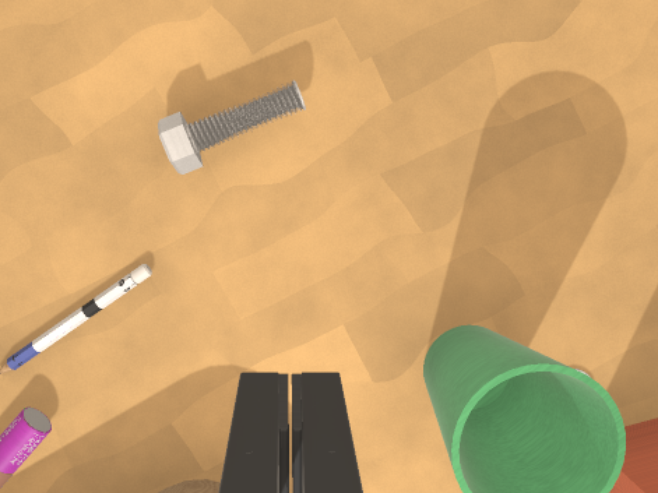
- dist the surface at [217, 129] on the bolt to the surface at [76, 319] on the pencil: 122 mm
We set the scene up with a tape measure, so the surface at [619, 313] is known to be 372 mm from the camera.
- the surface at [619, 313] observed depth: 372 mm
